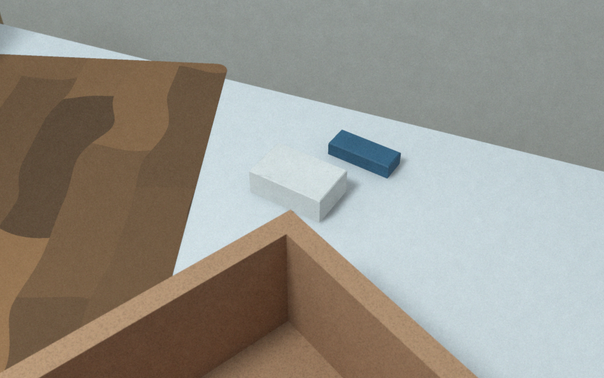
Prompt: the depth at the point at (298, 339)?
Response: About 0.403 m

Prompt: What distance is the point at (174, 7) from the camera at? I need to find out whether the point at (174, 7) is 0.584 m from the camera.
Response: About 0.857 m

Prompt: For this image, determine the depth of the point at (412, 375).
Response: About 0.322 m

